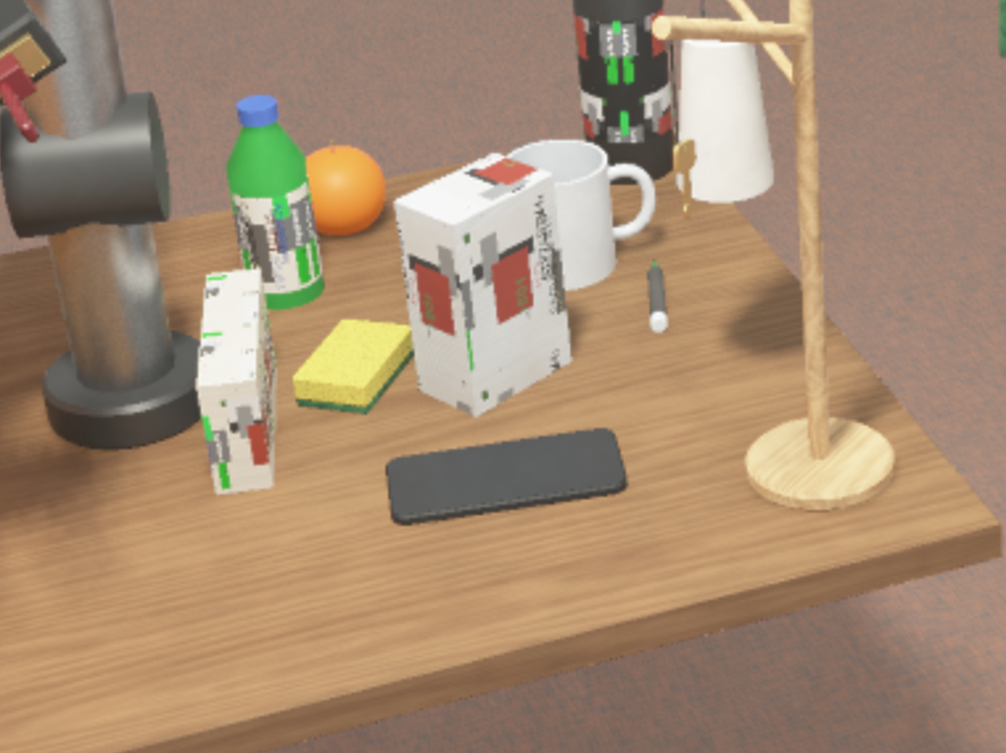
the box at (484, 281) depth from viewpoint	170 centimetres
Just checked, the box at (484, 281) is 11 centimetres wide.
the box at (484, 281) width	11 centimetres
